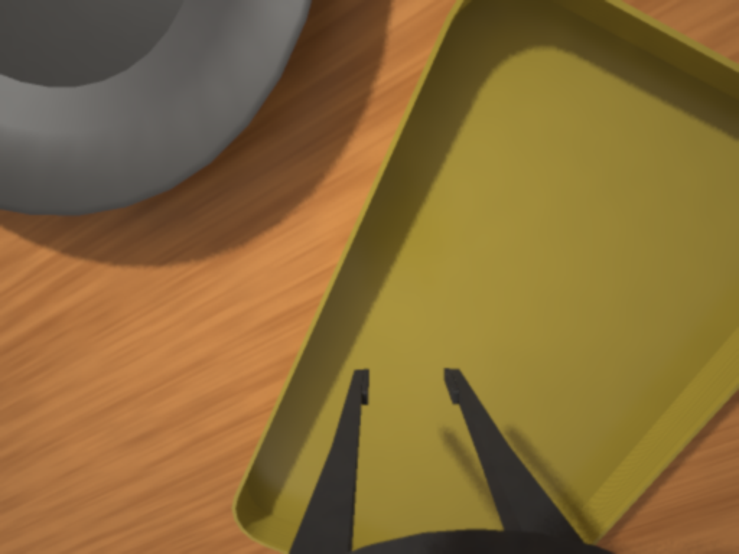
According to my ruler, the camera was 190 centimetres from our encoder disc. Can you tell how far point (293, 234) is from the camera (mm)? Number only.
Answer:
187
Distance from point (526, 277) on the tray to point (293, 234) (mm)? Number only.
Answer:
112
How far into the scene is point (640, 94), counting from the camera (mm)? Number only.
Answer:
158
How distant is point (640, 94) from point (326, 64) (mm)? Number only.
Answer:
127
